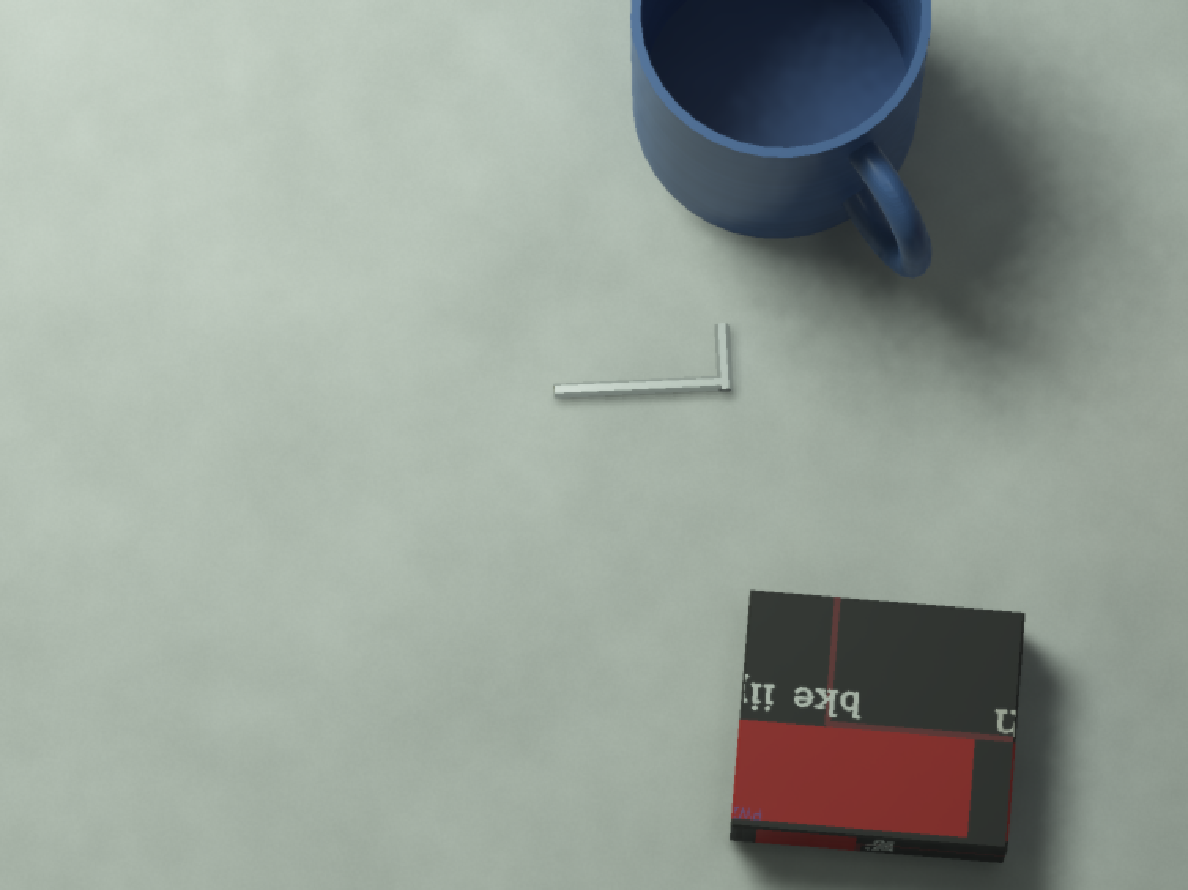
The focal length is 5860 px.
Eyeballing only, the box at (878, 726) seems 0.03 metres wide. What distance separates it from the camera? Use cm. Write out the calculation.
Physical span ≈ 8.5 cm
Edge pixels: (739, 715), (1016, 738)
Apparent span = sqrt((1016 - 739)^2 + (738 - 715)^2) = 278 px
Distance = focal length * physical span / apparent span = 5860 * 8.5 / 278 = 179.2 cm
